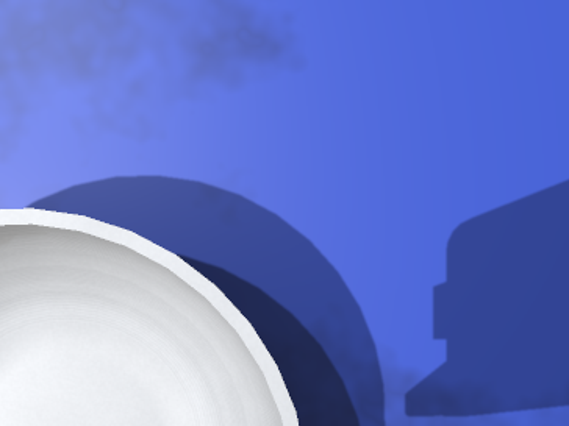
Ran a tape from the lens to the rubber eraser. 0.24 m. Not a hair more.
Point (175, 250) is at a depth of 0.17 m.
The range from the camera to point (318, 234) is 0.17 m.
